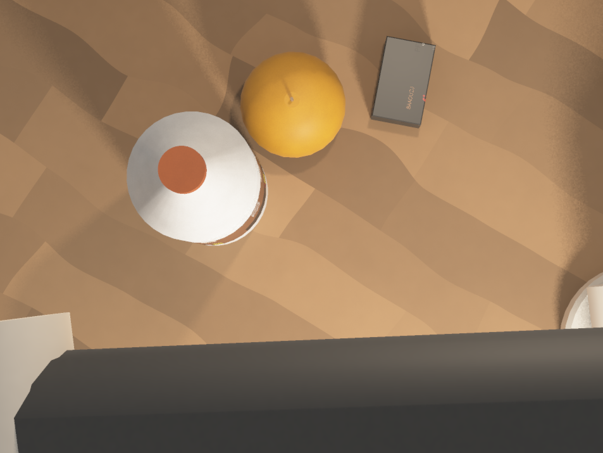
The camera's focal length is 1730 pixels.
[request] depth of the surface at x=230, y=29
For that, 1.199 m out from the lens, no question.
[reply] 1.199 m
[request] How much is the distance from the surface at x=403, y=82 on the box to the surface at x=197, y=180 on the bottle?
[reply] around 0.277 m
